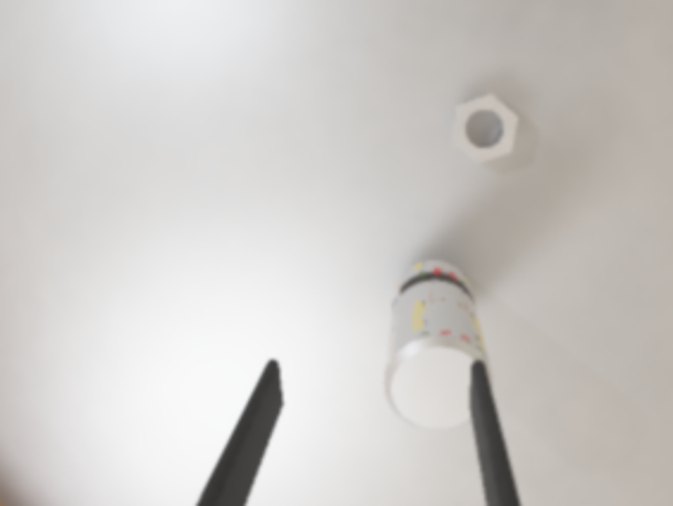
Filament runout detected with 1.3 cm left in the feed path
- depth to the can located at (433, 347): 25.8 cm
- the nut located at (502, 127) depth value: 34.2 cm
